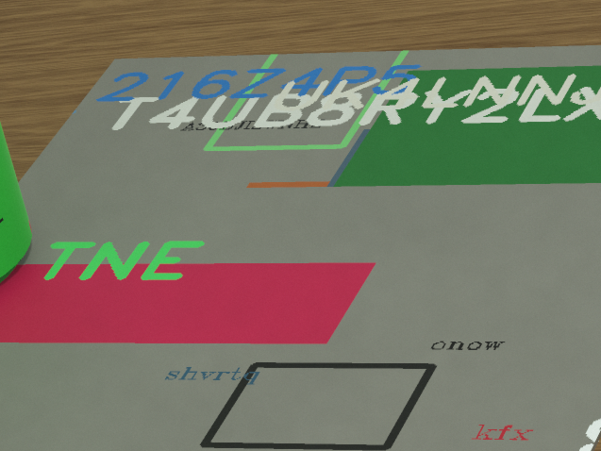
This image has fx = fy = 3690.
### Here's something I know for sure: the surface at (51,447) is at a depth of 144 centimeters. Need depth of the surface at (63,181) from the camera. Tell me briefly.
The camera is 164 centimeters from the surface at (63,181).

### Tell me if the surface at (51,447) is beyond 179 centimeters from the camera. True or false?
False.

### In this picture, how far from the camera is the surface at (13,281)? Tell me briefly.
That's 156 centimeters.

